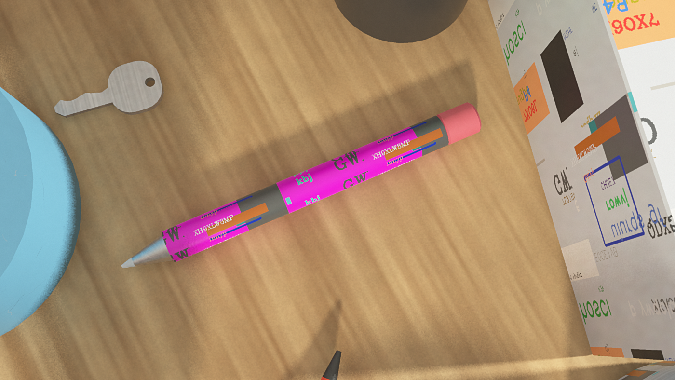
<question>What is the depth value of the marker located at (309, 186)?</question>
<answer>10.6 inches.</answer>
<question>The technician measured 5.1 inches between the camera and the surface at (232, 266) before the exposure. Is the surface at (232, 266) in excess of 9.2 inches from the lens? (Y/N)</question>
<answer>N.</answer>
